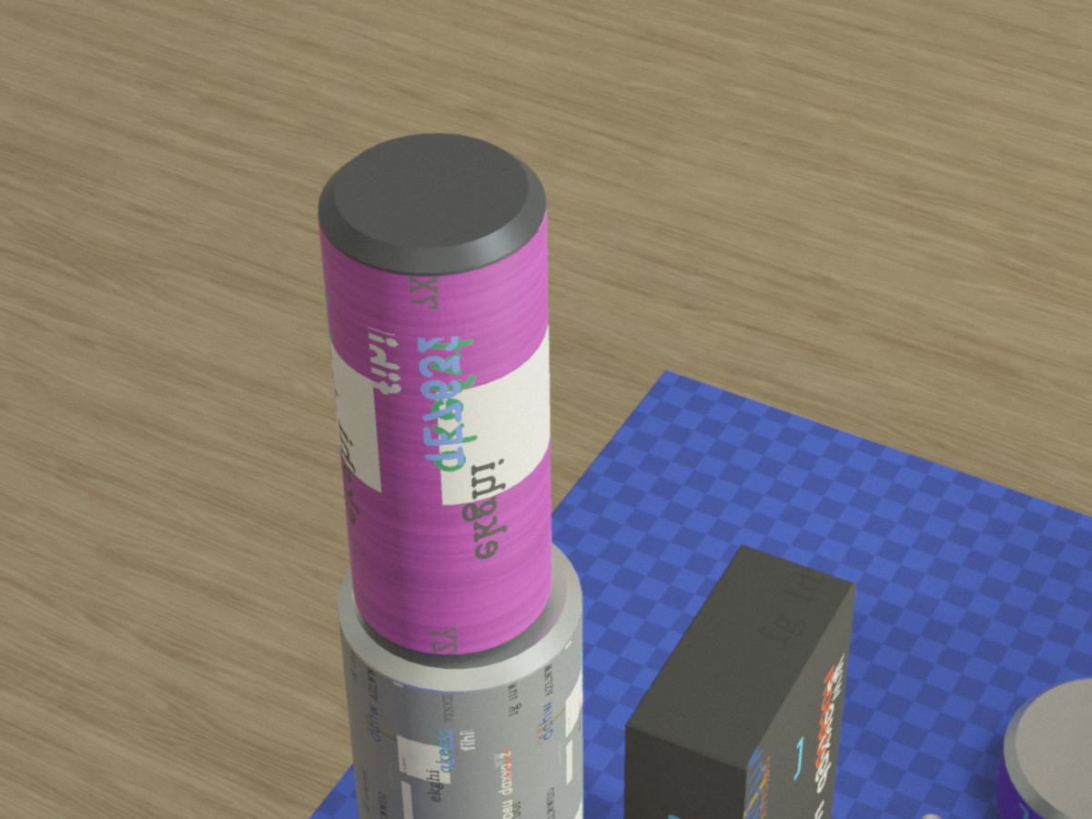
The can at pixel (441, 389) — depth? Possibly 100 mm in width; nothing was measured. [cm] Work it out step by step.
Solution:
Physical size ≈ 5.2 cm
Endpoints: (335, 396), (549, 393)
Size in pixels = √((549 − 335)² + (396 − 393)²) = 214 px
Focal length ≈ 2360 px
Depth = focal length × physical size / size in pixels = 2360 × 5.2 / 214 = 57.3 cm
